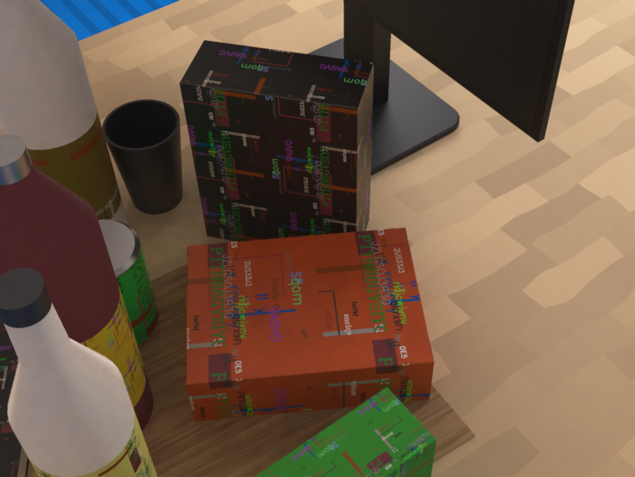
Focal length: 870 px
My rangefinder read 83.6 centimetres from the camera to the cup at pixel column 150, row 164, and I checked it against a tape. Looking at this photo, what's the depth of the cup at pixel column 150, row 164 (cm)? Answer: 83.6
